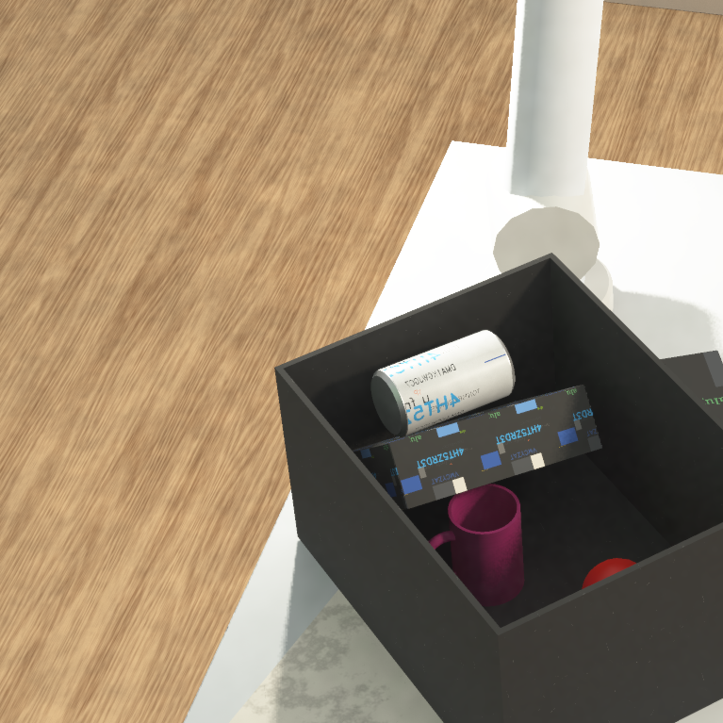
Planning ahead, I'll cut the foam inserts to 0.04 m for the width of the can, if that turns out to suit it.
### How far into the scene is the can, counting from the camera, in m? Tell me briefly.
2.4 m or so.

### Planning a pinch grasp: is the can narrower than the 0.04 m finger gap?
No

